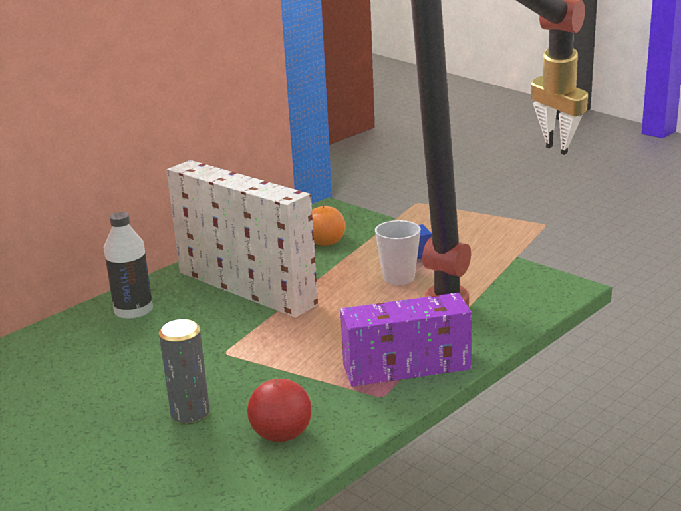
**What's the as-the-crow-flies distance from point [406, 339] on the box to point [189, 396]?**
1 foot

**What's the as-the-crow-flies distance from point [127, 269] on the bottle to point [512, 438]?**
4 feet

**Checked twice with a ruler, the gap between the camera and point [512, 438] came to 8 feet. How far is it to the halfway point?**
4 feet

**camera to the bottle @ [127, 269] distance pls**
5 feet

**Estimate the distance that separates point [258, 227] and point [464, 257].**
1 foot

